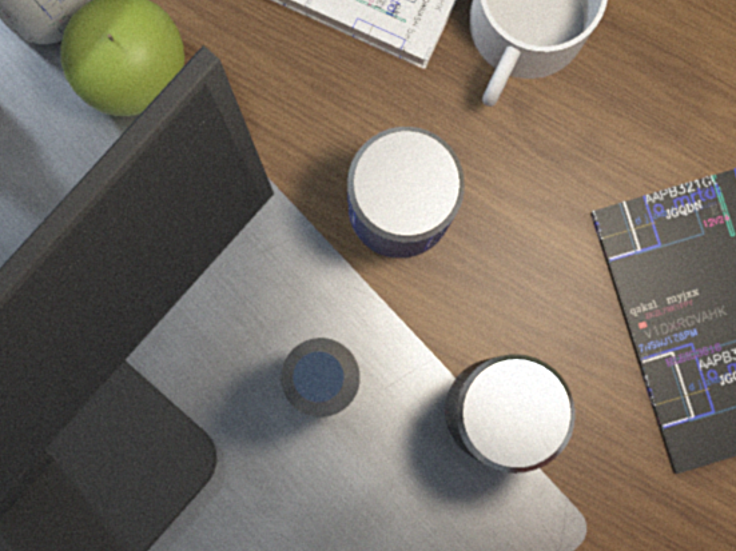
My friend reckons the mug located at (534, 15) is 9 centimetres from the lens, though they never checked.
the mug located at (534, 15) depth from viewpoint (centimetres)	92
